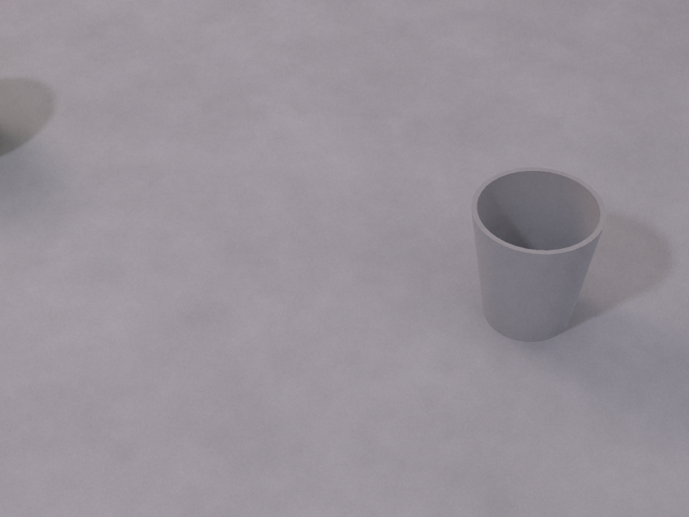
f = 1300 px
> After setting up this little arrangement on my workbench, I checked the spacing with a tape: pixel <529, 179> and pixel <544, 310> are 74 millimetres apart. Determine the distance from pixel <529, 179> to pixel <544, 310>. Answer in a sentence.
That's given as 74 millimetres.
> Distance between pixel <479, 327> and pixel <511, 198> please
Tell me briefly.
Straight line: 75 millimetres.
